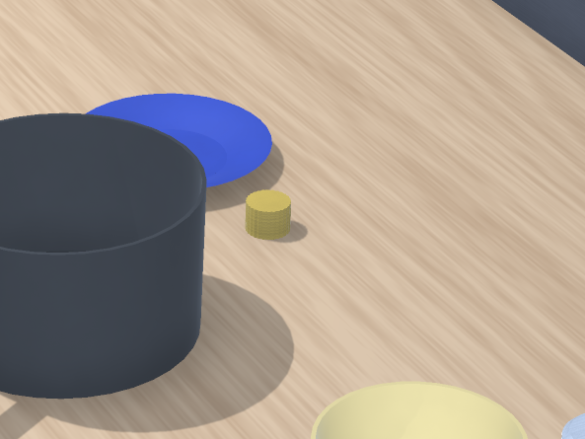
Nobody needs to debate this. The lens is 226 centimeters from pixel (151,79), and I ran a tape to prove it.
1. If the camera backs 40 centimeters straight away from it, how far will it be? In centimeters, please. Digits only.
266
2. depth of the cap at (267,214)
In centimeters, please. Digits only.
203
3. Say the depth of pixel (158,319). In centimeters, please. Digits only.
185
